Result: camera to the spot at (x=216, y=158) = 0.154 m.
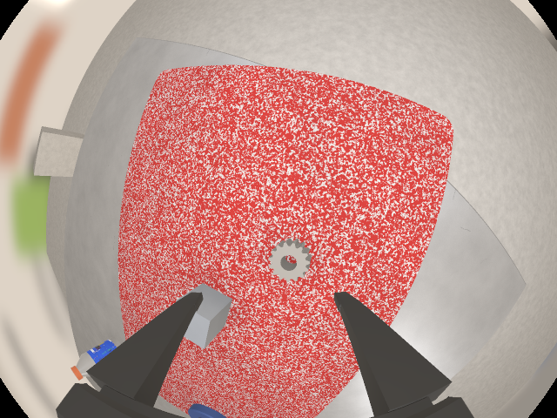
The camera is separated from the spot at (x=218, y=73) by 0.151 m.
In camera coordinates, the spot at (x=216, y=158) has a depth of 0.154 m.
